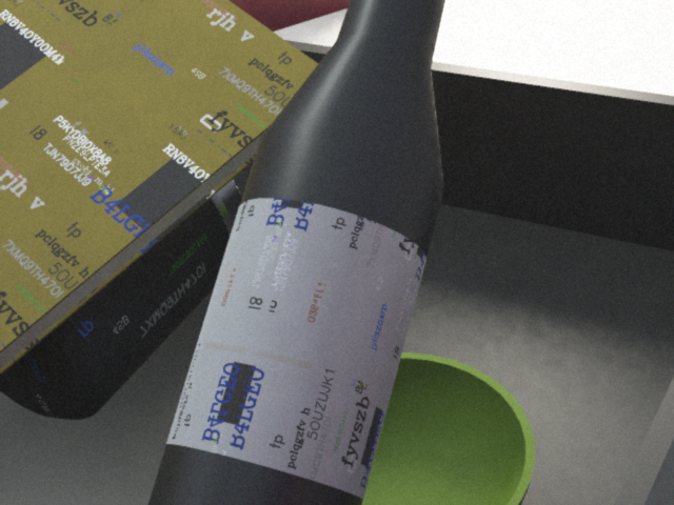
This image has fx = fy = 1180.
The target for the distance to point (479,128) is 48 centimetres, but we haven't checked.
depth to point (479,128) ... 52 centimetres
